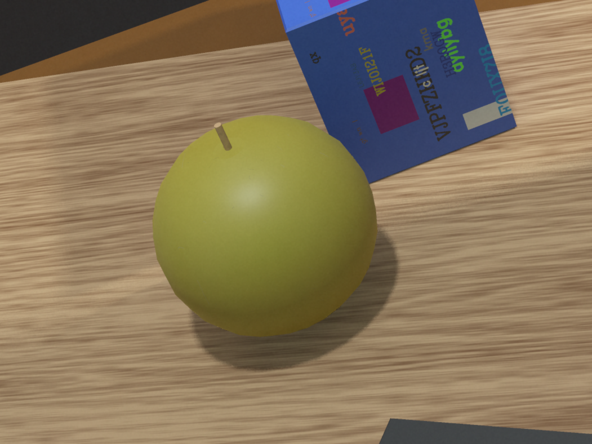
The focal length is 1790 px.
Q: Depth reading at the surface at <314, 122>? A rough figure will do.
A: about 72cm
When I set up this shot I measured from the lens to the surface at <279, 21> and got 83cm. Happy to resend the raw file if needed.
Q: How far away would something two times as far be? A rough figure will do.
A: 166cm
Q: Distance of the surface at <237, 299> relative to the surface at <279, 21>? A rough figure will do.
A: about 24cm
